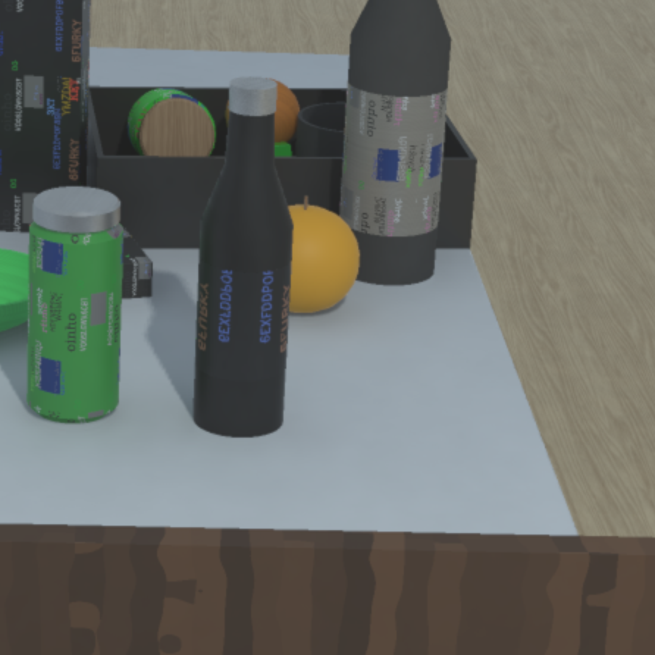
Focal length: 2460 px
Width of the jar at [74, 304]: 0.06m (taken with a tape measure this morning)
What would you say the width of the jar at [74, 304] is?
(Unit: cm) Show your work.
True span = 6.0 cm (your figure)
So the width is 6.0 cm.
